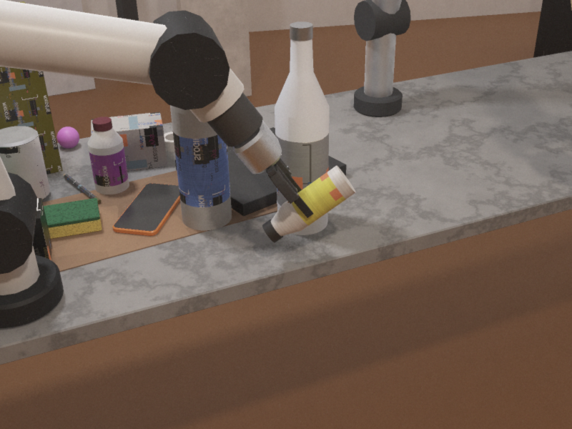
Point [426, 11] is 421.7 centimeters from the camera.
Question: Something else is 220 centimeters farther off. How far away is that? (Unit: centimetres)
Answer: 641.7 centimeters

